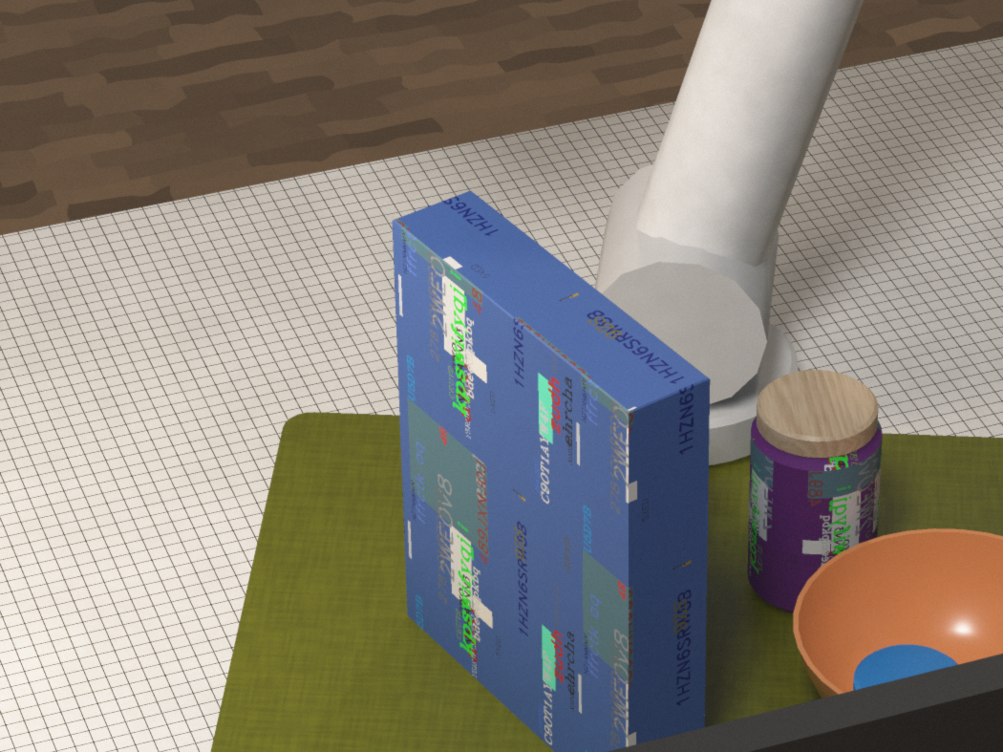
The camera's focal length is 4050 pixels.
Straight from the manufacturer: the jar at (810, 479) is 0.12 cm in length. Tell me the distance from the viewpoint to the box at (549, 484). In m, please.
About 2.1 m
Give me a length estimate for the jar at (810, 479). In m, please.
It looks closer to 0.12 m, so I'd double-check that 0.12 cm.
